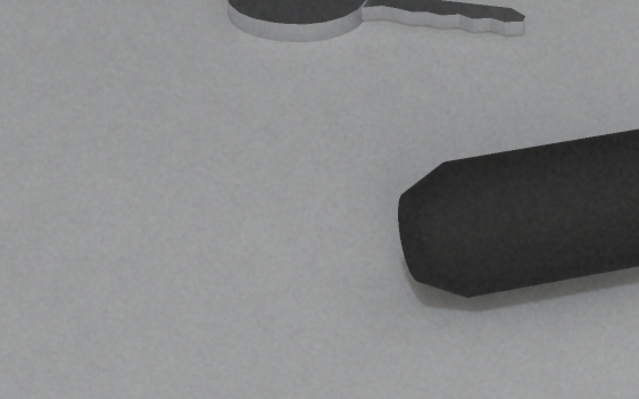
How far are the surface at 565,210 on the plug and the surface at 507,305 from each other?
I'd say 0.018 meters.
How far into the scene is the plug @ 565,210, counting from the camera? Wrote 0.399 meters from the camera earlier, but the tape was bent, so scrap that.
I'd estimate 0.403 meters.
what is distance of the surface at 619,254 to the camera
About 0.408 meters.
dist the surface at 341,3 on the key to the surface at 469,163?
I get 0.088 meters.
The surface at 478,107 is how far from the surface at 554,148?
Approximately 0.053 meters.
